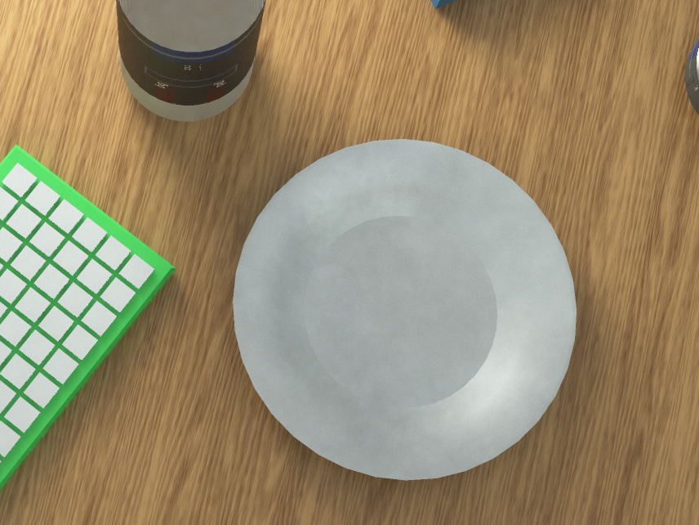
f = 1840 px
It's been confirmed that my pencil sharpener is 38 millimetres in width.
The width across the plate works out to 214 millimetres.
